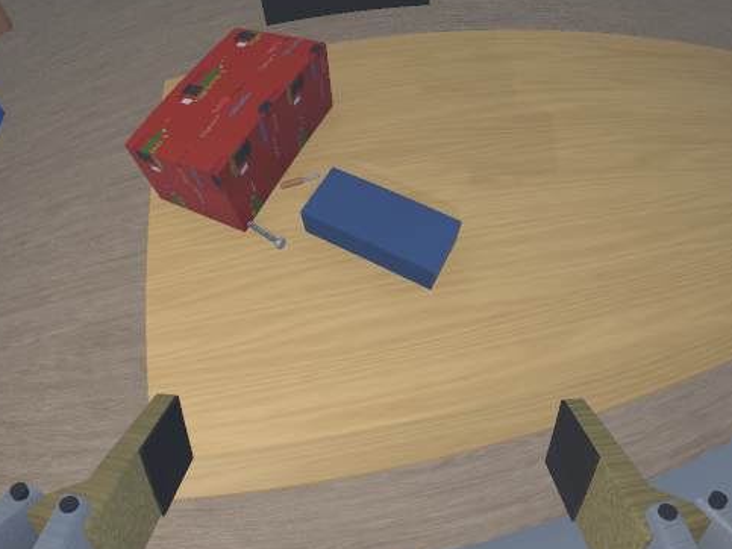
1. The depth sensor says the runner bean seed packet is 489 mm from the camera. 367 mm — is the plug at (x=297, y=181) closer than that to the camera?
No
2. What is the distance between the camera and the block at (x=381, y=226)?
391 mm from the camera.
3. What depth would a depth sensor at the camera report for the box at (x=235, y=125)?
I'd say 372 mm.
